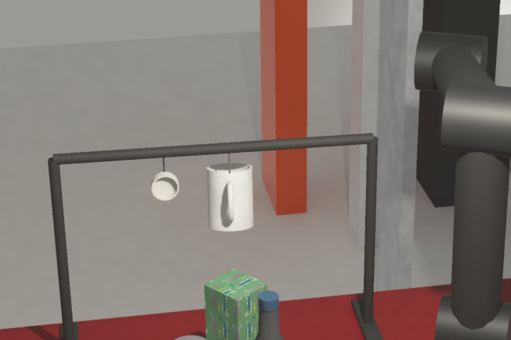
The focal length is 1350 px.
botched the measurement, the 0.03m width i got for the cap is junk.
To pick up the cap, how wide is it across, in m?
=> roughly 0.05m
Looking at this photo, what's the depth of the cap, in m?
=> roughly 2.27m
